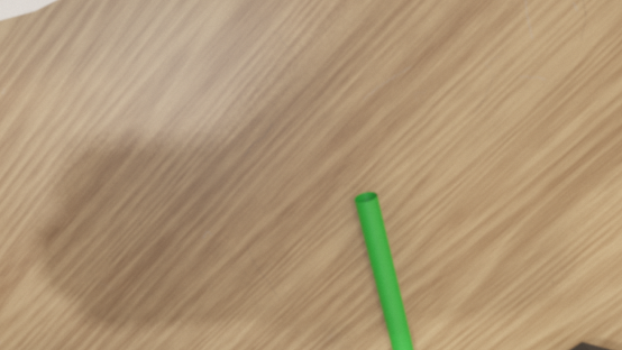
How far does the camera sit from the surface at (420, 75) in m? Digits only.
0.144
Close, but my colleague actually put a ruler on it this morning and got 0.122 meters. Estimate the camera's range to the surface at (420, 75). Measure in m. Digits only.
0.122
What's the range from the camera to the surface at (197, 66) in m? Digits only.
0.119
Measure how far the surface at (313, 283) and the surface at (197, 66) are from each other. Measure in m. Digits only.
0.058
